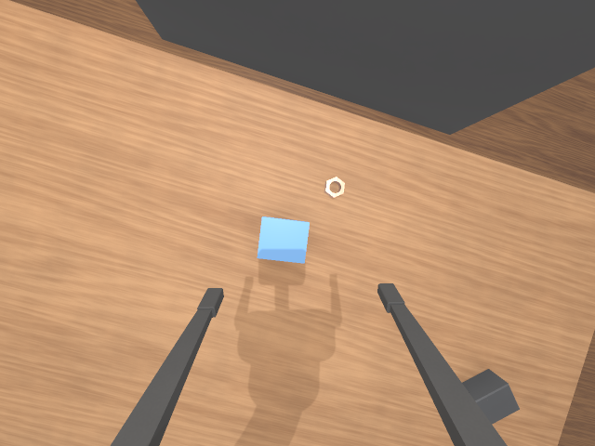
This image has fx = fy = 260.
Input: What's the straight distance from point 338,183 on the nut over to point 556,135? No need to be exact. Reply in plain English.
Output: approx 48 in
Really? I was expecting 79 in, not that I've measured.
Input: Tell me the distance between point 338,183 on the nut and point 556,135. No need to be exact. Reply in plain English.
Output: It comes to 48 in.
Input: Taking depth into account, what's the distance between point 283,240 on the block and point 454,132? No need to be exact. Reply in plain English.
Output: That's roughly 38 in.
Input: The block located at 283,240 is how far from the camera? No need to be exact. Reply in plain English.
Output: That's 14 in.
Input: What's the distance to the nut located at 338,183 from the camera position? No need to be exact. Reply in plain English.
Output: That's 15 in.
